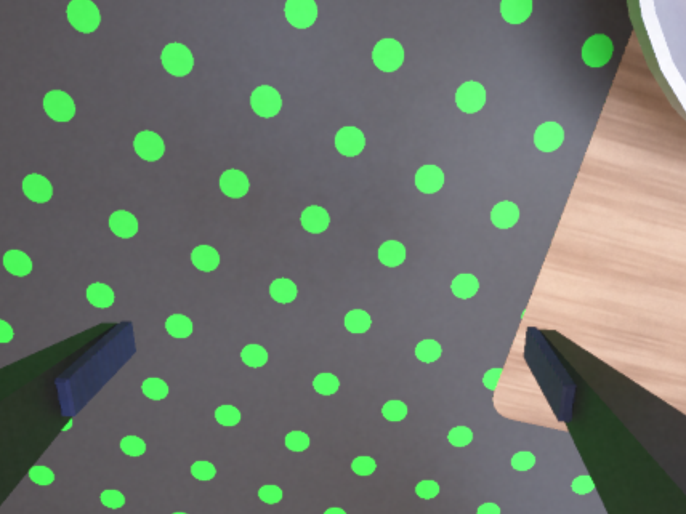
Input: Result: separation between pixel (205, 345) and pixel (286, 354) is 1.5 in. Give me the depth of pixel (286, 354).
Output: 9.4 in.
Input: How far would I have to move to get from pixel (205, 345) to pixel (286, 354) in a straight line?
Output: 1.5 in.
